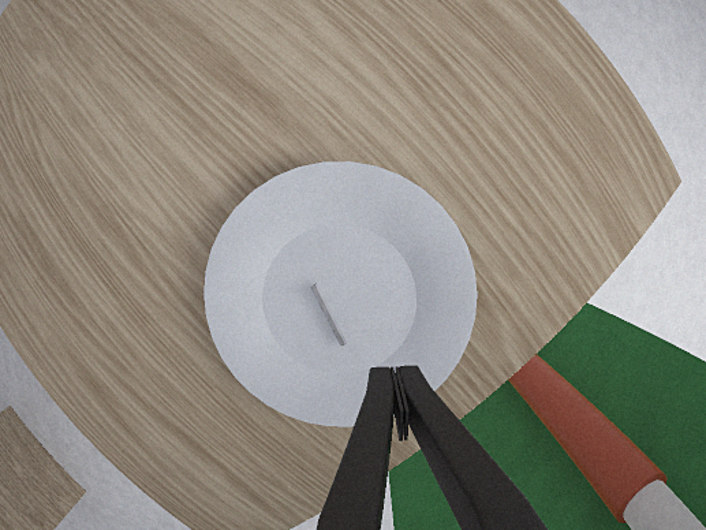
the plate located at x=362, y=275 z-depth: 10 in.
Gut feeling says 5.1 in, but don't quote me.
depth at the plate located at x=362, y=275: 10 in.
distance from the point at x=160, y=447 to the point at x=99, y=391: 3.4 in.
